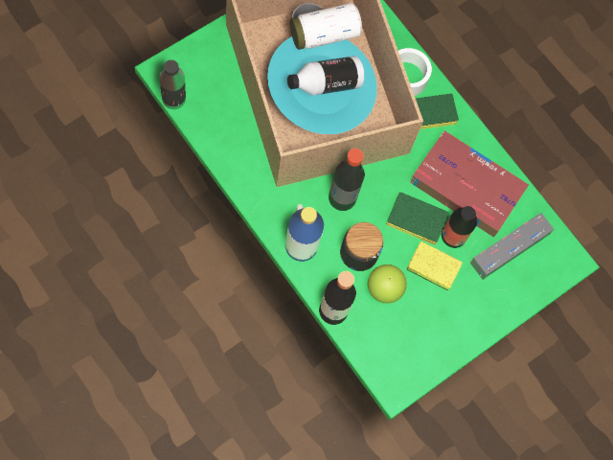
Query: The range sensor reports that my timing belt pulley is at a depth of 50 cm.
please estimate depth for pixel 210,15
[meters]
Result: 3.3 metres
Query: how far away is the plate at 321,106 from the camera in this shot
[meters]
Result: 2.34 metres
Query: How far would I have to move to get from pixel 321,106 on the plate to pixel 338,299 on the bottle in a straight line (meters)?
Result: 0.46 metres
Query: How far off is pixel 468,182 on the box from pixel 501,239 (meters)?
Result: 0.14 metres
